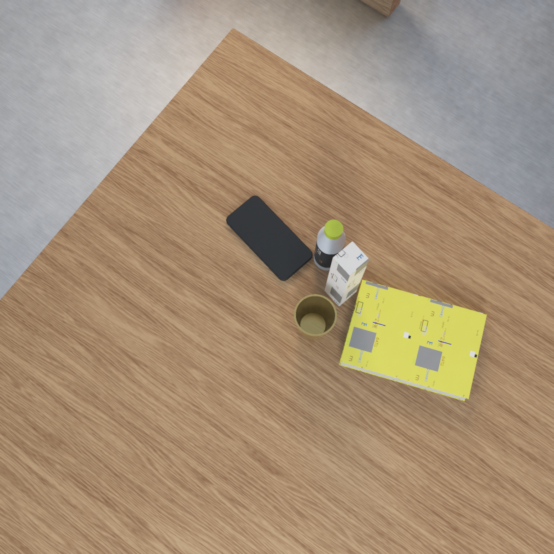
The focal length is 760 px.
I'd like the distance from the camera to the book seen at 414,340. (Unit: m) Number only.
1.29

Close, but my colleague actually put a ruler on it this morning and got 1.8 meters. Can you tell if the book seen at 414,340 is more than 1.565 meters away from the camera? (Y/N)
Y.

